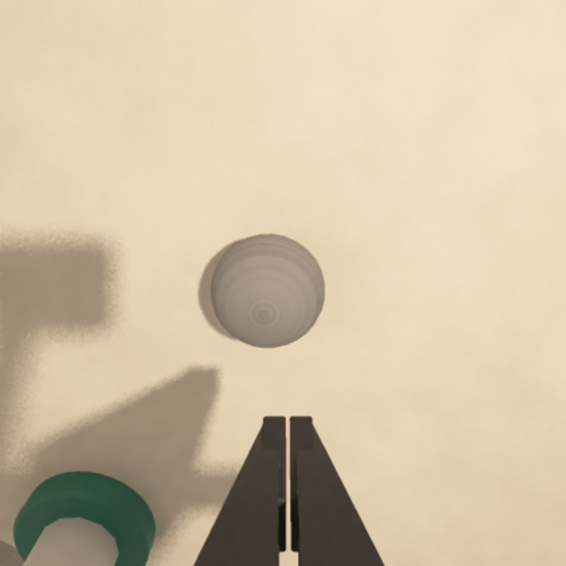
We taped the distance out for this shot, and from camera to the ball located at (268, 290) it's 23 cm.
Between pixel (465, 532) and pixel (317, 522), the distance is 30.1 cm.
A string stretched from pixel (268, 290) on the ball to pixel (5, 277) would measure 16.9 cm.
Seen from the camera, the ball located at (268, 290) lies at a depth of 23 cm.
